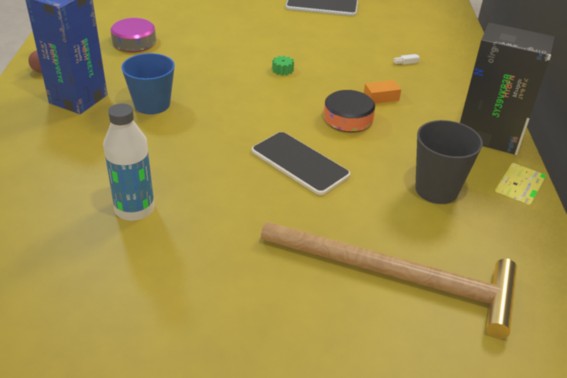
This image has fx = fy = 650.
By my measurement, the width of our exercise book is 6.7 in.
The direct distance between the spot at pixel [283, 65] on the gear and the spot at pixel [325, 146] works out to 9 in.
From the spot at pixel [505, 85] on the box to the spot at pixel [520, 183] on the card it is 6 in.
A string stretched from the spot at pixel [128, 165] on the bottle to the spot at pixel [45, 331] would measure 8.8 in.
